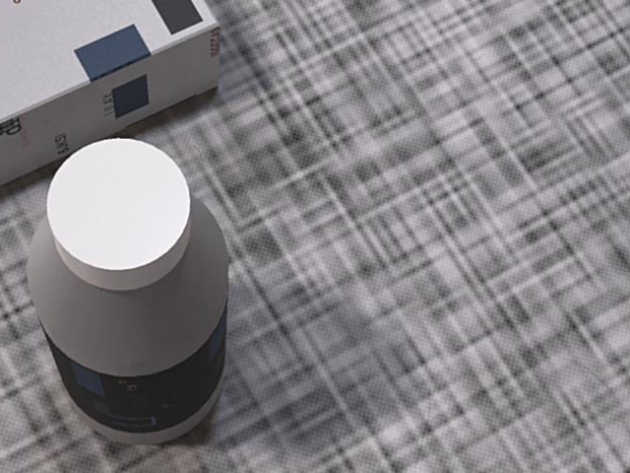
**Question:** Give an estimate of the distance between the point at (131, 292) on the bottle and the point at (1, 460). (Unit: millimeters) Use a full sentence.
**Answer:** Measured point to point, the point at (131, 292) on the bottle and the point at (1, 460) are 116mm apart.

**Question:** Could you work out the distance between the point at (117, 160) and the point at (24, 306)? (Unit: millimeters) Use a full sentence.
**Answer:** The direct distance between the point at (117, 160) and the point at (24, 306) works out to 129mm.

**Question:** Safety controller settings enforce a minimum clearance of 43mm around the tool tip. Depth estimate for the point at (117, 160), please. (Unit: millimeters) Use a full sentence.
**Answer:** The range from the camera to the point at (117, 160) is 286mm.

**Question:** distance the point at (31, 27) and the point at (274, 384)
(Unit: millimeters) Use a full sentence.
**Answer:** The vector from the point at (31, 27) to the point at (274, 384) has a length of 127mm.

